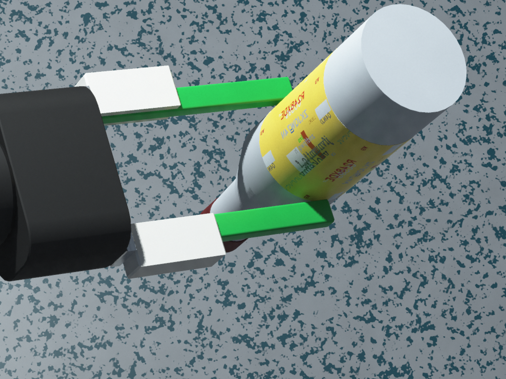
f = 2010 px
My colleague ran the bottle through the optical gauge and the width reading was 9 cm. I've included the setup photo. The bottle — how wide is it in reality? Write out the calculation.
Physical span: about 9.0 cm (as stated)
Answer: 9.0 cm
